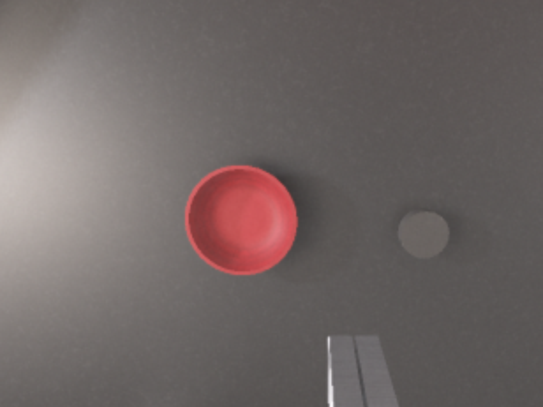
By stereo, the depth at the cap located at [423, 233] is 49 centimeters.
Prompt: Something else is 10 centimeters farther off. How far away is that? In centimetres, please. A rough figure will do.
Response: 59 centimeters

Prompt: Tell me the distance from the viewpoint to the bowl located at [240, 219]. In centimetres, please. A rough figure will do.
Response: roughly 52 centimeters

